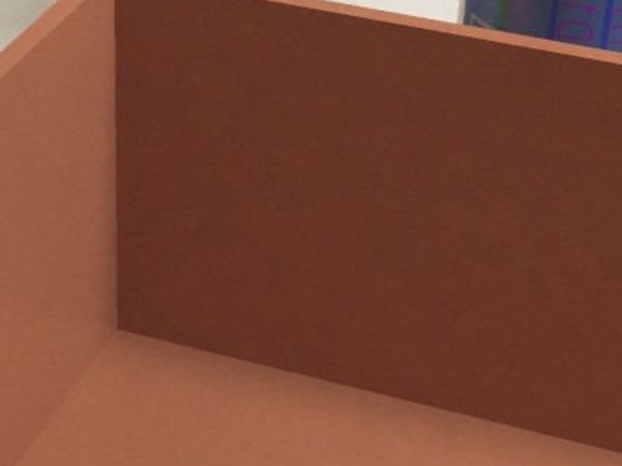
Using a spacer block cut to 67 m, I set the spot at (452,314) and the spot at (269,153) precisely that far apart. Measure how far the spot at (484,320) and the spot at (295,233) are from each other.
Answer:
57 millimetres.
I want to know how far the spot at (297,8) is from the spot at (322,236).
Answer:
68 millimetres.
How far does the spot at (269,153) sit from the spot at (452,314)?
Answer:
About 67 millimetres, going by the photo. Is 67 m a typo?
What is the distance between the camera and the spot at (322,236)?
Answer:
482 millimetres.
